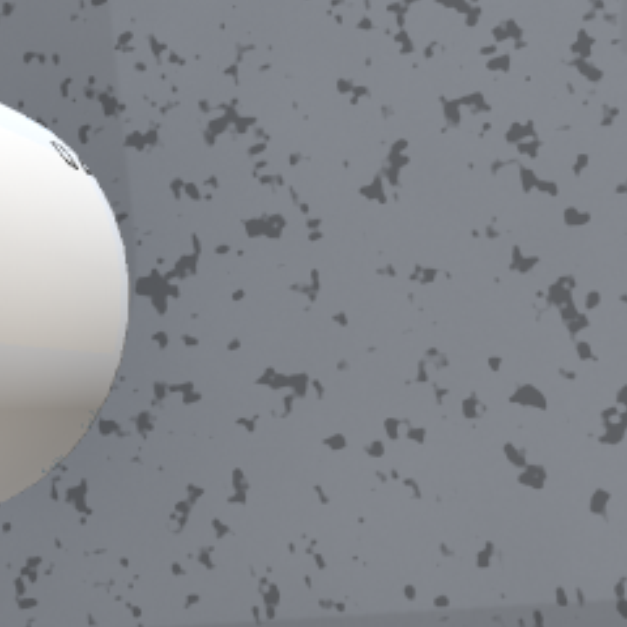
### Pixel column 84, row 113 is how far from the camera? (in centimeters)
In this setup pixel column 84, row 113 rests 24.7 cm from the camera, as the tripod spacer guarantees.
24.7 cm

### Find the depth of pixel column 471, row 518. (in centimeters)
22.5 cm

